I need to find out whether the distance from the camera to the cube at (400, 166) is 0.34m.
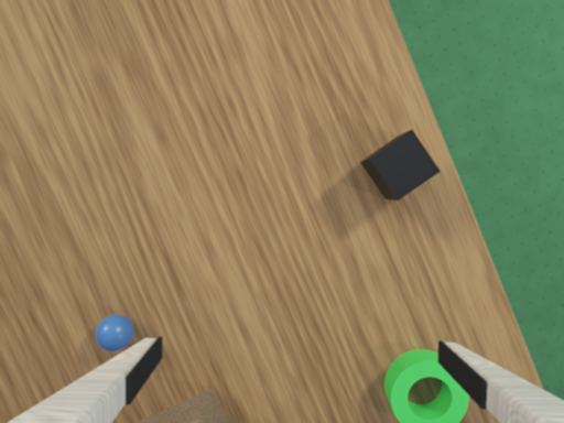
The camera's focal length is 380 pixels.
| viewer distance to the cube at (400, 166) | 0.25m |
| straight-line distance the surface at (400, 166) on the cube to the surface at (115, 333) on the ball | 0.23m |
